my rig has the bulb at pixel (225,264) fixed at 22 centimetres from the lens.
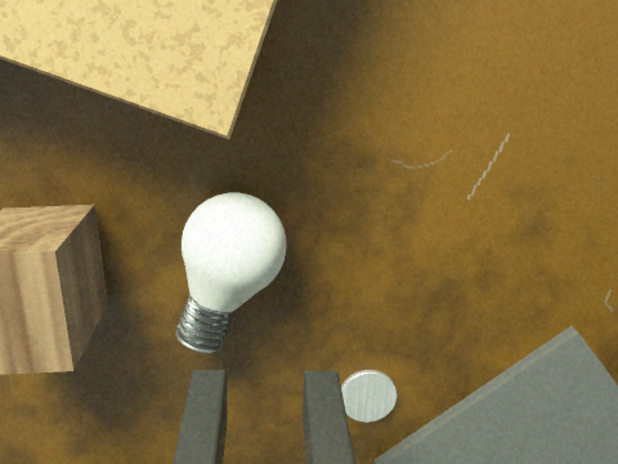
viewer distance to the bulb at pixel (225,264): 22 centimetres
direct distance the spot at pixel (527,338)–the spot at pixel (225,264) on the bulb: 14 centimetres
